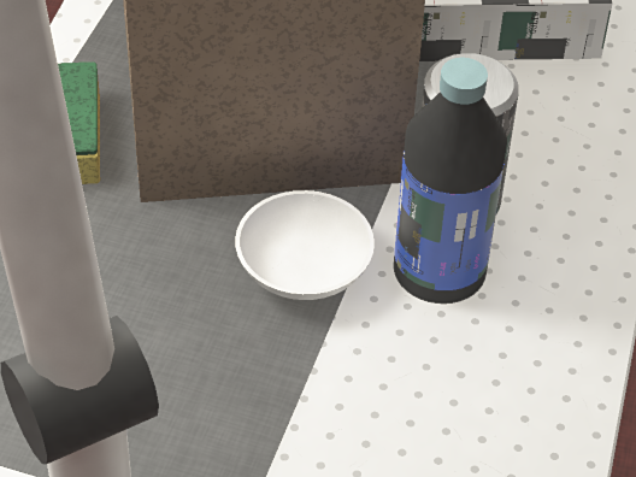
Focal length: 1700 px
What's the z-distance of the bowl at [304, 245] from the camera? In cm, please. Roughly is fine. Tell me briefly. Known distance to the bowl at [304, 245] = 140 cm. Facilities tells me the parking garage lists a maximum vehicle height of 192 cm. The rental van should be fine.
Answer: That's 140 cm.
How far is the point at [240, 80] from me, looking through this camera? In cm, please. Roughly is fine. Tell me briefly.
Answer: That's 134 cm.
